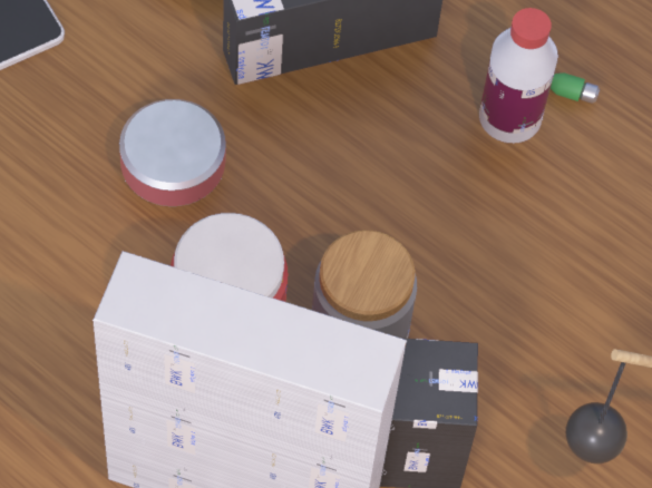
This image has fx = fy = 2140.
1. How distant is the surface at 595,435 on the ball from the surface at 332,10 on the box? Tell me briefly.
I'd say 0.43 meters.
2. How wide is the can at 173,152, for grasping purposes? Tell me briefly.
About 0.08 meters across.
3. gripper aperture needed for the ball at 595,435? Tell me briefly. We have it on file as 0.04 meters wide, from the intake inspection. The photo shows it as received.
It's 0.04 meters, as stated.
